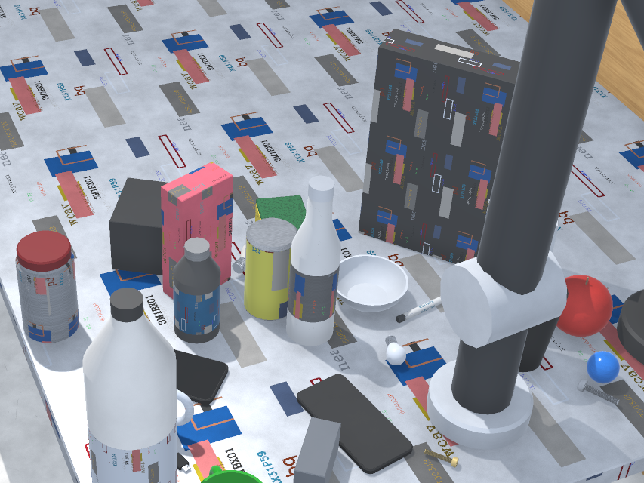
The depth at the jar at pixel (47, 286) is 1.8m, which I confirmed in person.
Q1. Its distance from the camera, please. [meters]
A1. 1.8m

